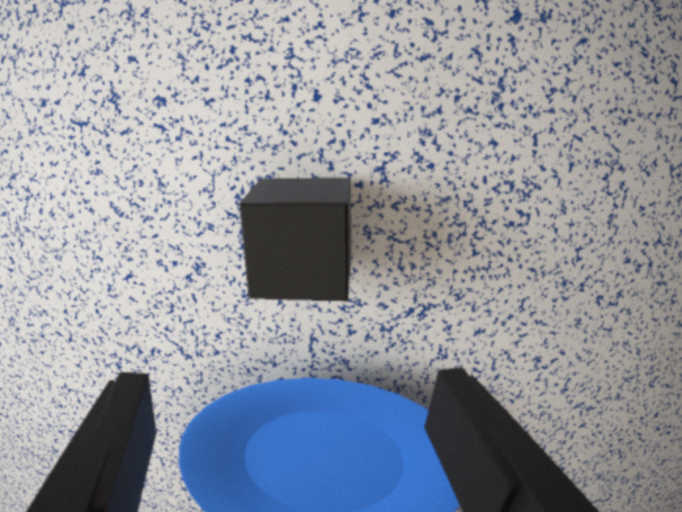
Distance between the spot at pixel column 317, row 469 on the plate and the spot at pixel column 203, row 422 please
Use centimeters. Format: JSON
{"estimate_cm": 8.5}
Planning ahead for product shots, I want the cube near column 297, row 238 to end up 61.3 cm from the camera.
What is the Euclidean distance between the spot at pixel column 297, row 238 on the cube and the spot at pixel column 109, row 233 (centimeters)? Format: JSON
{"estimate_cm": 11.9}
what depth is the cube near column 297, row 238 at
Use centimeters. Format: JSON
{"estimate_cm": 18}
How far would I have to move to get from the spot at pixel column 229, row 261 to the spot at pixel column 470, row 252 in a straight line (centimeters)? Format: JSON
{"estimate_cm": 12.1}
